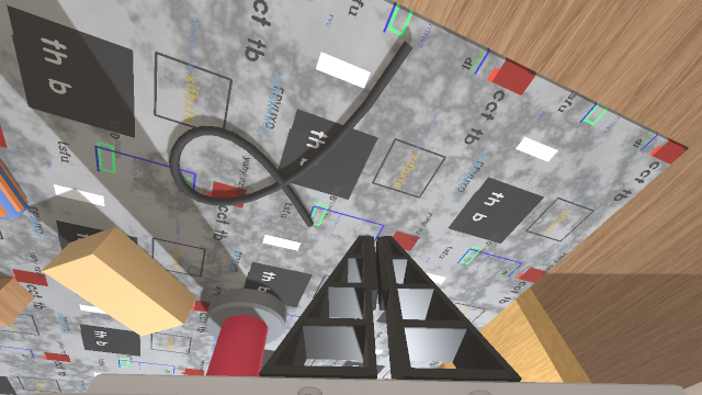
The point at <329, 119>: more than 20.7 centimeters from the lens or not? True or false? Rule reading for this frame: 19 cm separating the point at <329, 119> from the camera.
false
